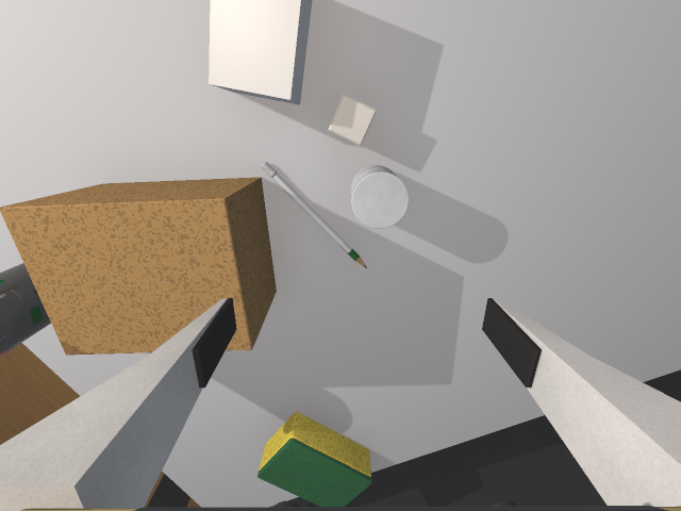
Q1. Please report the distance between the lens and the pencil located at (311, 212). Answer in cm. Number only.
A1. 27.3

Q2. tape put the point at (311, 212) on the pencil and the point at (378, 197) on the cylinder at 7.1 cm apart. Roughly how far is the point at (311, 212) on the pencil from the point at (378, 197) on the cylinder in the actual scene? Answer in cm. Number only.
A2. 7.1

